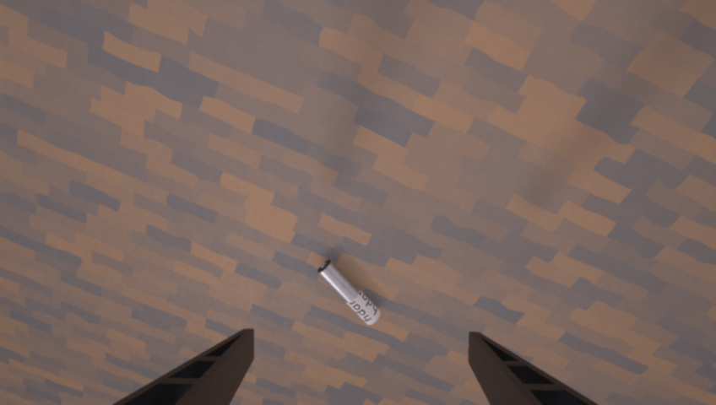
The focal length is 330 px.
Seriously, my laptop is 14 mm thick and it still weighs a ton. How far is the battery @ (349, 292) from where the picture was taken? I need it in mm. 180
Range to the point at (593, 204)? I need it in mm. 160
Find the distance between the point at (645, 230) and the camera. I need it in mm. 162
